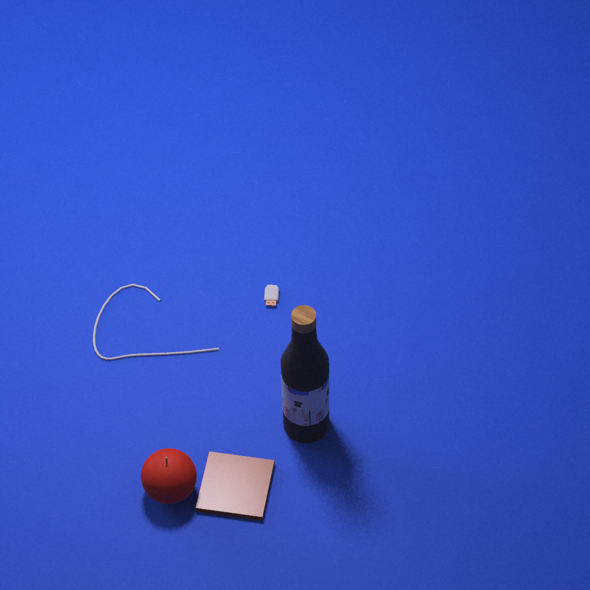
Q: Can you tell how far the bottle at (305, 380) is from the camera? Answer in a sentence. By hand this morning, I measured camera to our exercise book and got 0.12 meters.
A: I'd say 1.99 meters.
